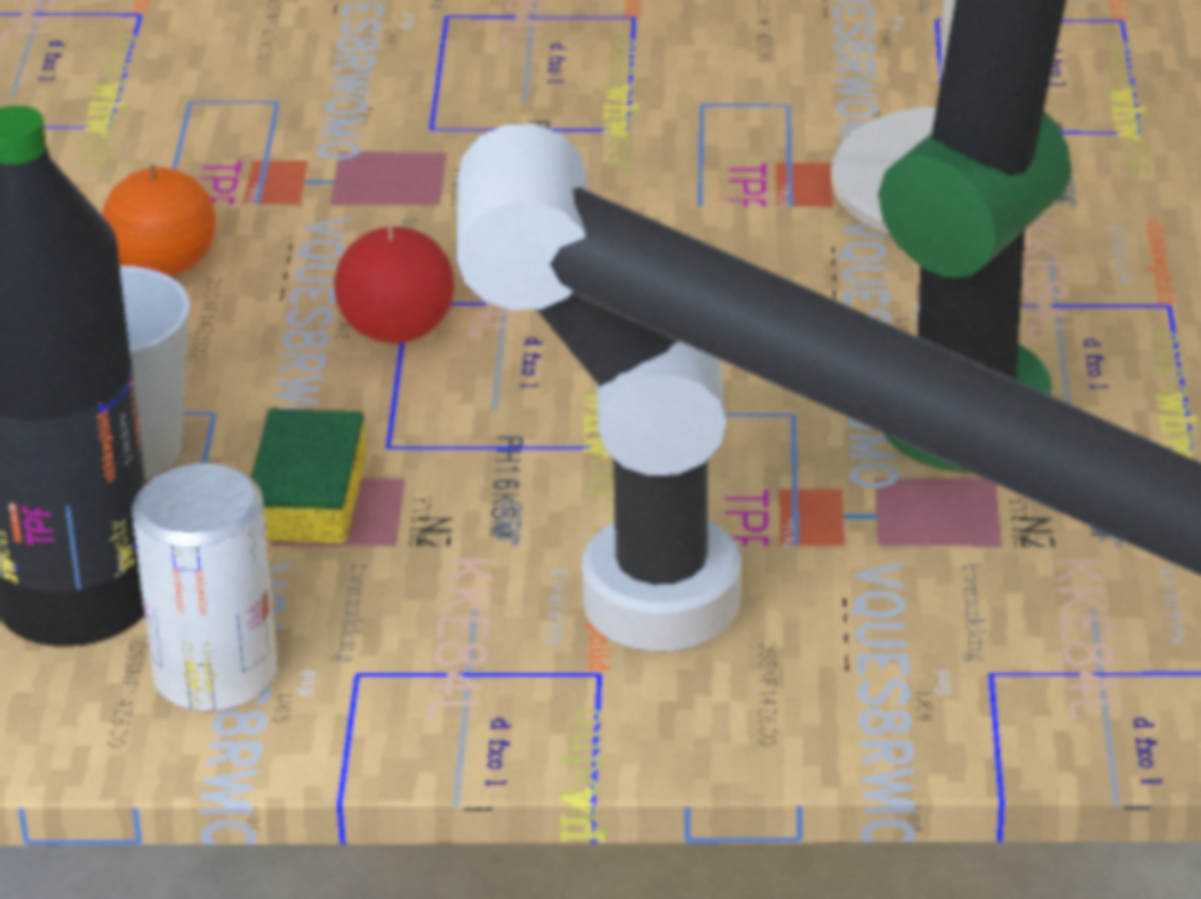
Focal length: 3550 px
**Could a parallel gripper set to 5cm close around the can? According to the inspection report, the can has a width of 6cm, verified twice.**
No

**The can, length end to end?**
12cm.

